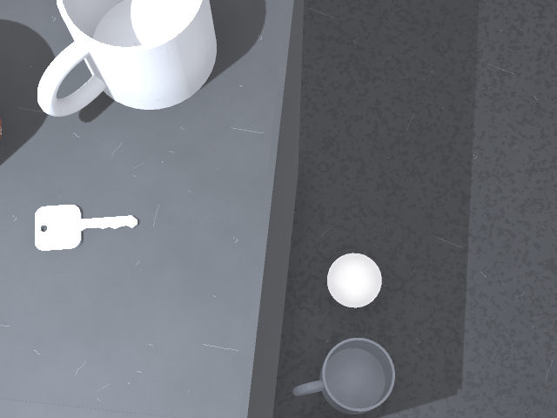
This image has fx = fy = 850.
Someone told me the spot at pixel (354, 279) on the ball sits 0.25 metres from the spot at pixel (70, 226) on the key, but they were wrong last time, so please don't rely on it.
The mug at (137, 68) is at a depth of 0.452 metres.
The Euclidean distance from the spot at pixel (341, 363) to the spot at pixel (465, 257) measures 0.214 metres.
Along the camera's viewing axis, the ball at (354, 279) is 1.04 metres out.
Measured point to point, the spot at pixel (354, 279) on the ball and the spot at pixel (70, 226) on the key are 0.6 metres apart.
